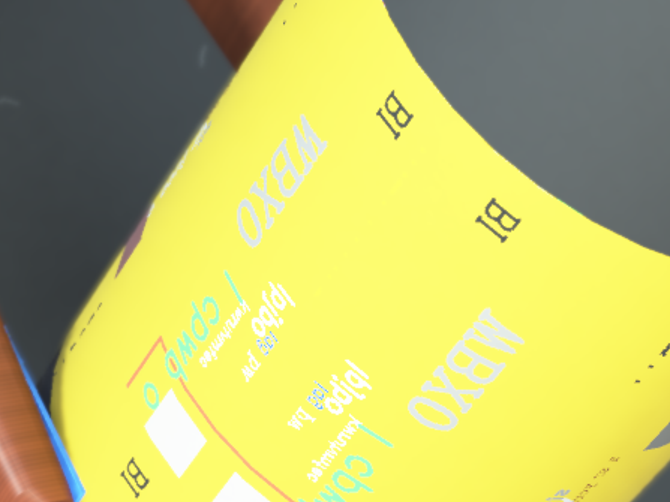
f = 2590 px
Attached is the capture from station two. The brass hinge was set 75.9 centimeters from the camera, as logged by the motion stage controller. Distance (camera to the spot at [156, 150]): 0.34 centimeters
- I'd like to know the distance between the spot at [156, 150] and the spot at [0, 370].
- approx. 18.9 centimeters
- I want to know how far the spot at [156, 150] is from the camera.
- It looks closer to 46.3 centimeters, so I'd double-check that 0.34 centimeters.
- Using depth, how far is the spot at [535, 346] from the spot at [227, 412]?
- approx. 3.6 centimeters
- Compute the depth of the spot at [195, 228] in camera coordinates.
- approx. 25.6 centimeters
